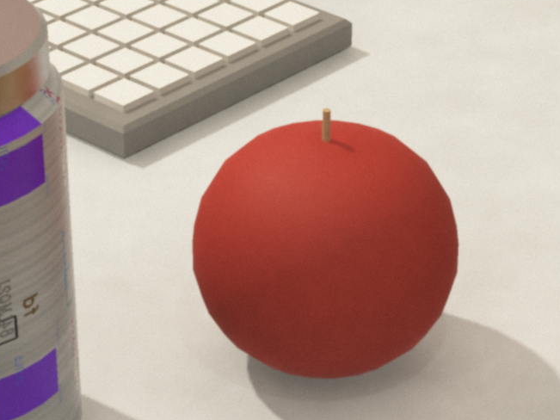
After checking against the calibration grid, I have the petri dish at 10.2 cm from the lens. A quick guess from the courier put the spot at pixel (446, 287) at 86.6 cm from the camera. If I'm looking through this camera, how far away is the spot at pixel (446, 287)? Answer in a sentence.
The spot at pixel (446, 287) is at a depth of 68 cm.
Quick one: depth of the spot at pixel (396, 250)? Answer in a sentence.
The spot at pixel (396, 250) is at a depth of 65.9 cm.
